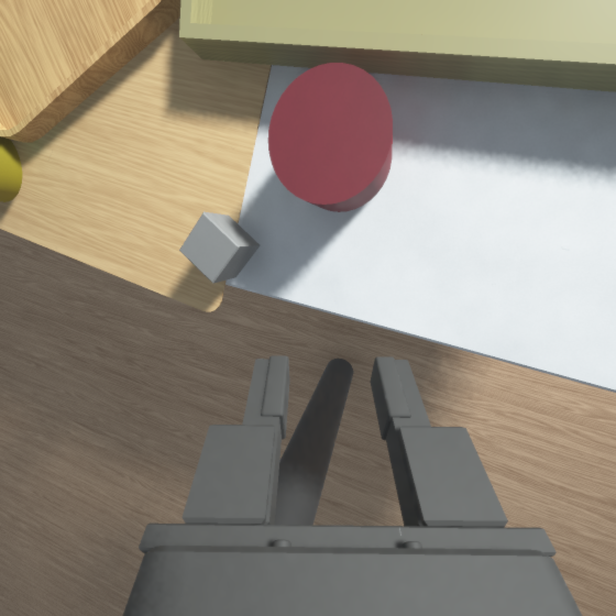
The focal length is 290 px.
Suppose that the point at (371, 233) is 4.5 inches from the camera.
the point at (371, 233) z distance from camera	4.5 inches
